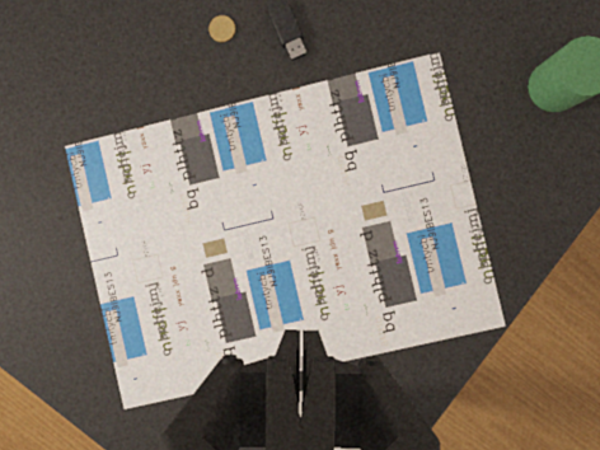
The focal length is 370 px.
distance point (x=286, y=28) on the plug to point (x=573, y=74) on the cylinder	20 centimetres
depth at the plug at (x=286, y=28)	27 centimetres
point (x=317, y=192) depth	28 centimetres
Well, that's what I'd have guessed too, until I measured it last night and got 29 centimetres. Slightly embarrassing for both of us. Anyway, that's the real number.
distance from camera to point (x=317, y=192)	29 centimetres
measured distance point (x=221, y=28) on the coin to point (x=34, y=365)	31 centimetres
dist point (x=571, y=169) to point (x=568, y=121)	4 centimetres
